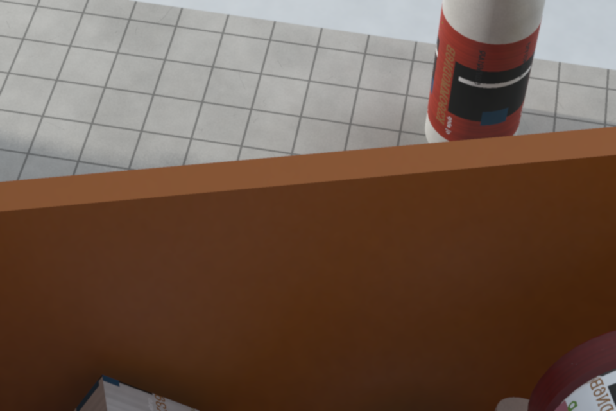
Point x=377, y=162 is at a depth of 49.6 cm.
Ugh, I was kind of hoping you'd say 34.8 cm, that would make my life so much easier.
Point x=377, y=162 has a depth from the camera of 49.6 cm.
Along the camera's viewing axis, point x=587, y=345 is 47.6 cm out.
